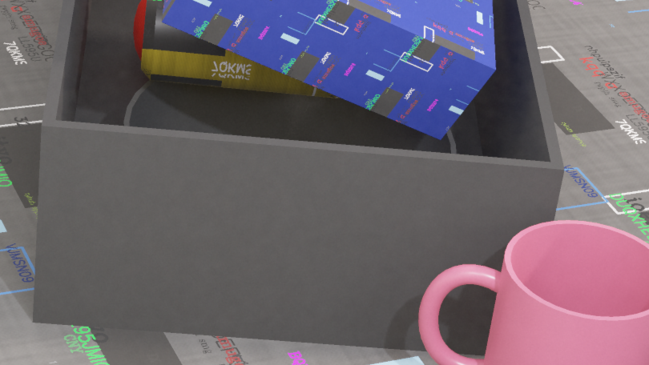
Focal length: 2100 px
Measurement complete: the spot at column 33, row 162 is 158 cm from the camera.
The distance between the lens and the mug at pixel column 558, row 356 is 129 cm.
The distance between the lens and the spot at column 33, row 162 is 158 cm.
